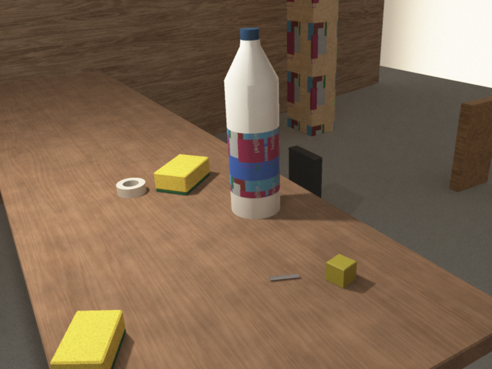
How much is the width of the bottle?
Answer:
8.5 centimeters.
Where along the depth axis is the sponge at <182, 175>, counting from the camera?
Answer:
93.5 centimeters.
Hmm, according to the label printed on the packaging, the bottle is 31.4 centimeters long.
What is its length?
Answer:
31.4 centimeters.
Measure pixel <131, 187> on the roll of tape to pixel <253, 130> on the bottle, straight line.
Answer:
29.8 centimeters.
